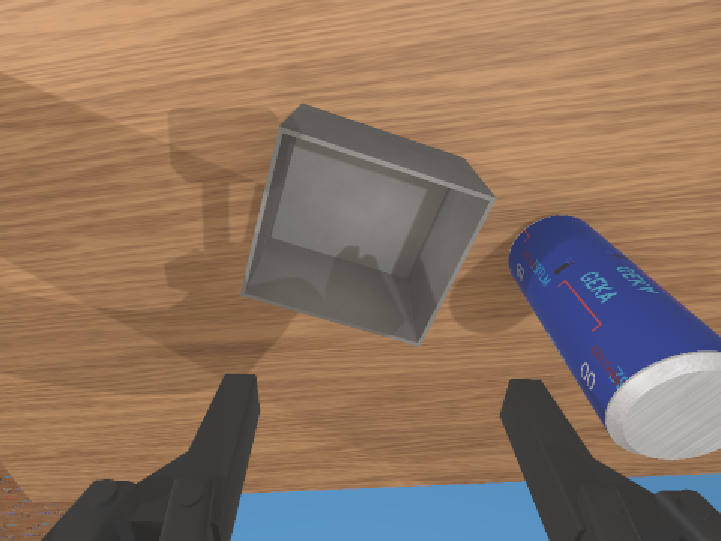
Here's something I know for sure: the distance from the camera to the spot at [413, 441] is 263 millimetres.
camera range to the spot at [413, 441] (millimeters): 263
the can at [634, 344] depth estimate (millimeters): 118
